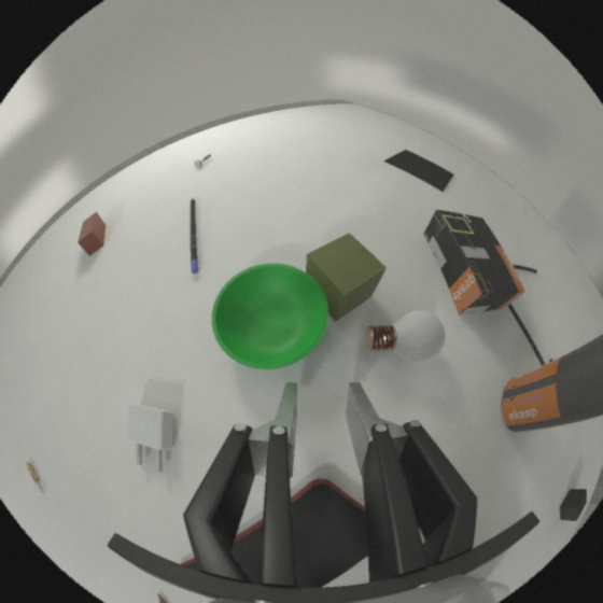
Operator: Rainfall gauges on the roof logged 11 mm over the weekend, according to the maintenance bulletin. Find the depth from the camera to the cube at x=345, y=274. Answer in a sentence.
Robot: I'd estimate 139 mm.
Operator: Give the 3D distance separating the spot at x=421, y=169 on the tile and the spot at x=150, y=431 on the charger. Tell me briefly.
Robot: Estimated: 472 mm.
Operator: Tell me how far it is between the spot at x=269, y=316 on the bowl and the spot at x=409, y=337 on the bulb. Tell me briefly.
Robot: Roughly 98 mm.
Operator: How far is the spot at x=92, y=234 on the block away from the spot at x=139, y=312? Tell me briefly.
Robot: Straight line: 158 mm.
